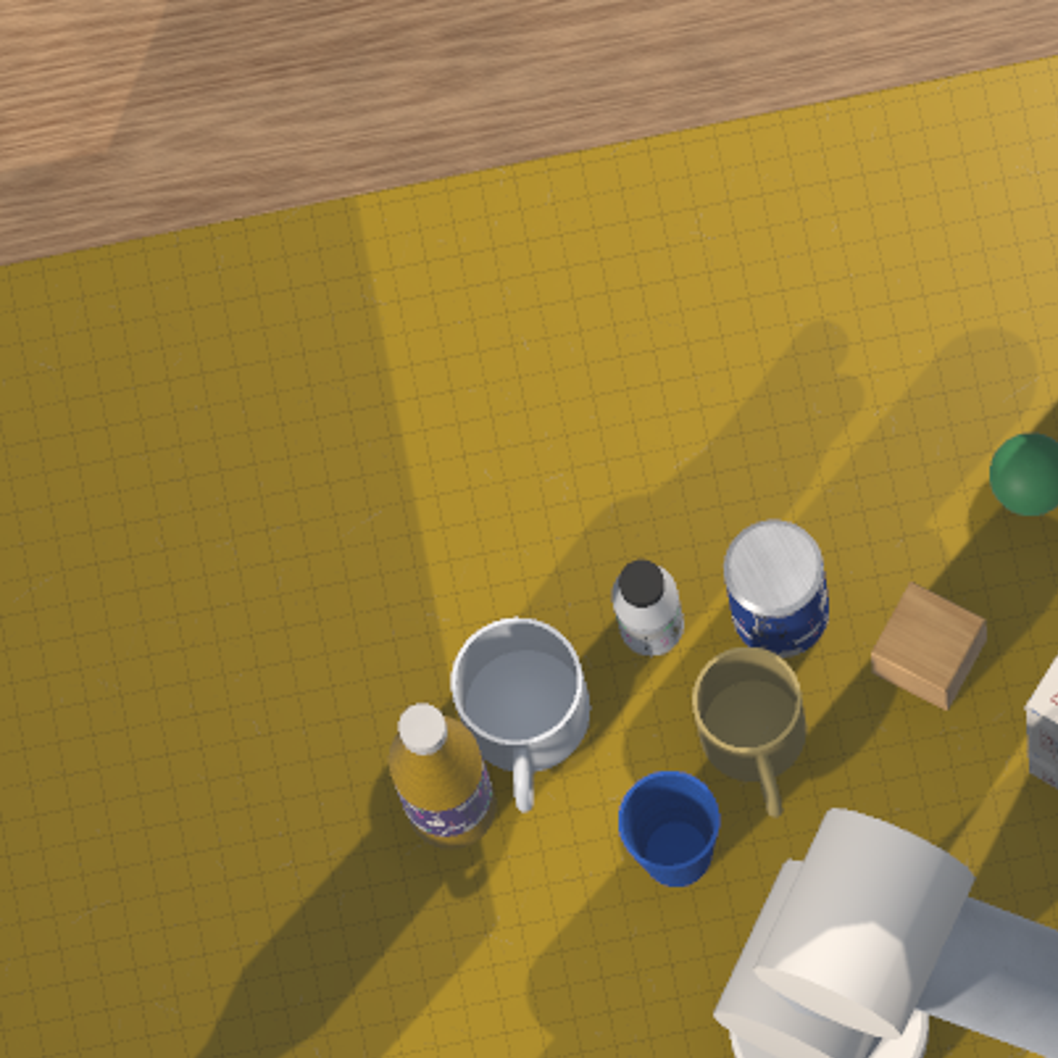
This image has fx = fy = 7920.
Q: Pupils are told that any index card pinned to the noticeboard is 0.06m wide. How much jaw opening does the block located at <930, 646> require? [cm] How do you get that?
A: Distance ~ 529.8 cm
Edge pixels: (888, 625), (970, 667)
Apparent span = sqrt((970 - 888)**2 + (667 - 625)**2) = 92 px
True span = distance * apparent span / focal length = 529.8 * 92 / 7920 = 6.2 cm
